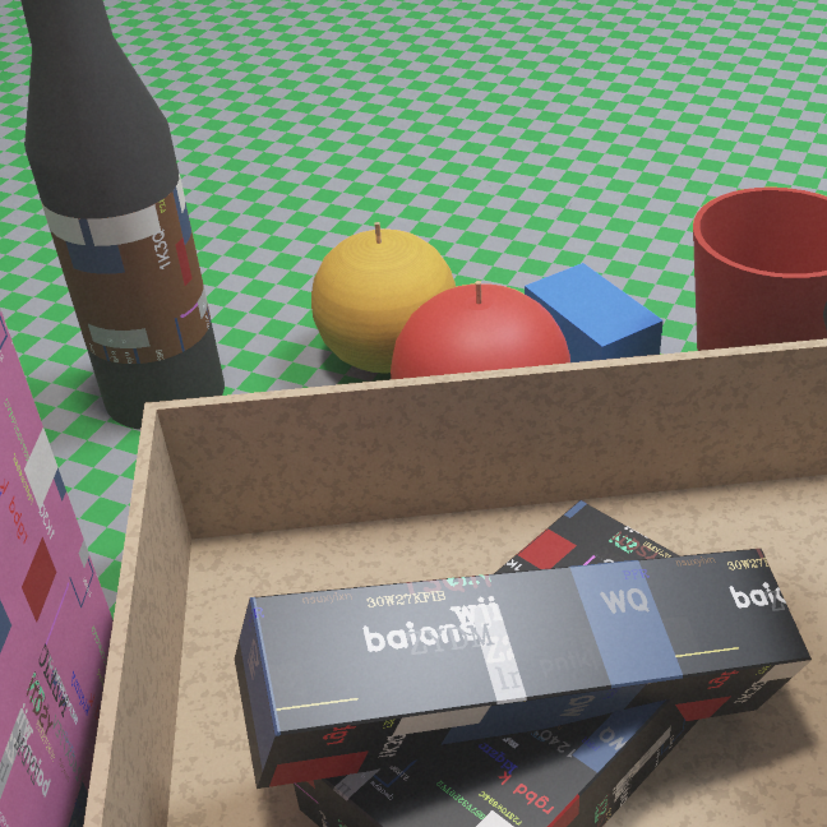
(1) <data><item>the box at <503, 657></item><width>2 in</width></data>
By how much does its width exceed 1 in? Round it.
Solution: 1 in
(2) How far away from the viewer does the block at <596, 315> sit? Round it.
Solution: 22 in
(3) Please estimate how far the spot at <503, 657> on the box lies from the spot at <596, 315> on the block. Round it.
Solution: 10 in
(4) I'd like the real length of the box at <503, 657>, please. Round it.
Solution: 7 in
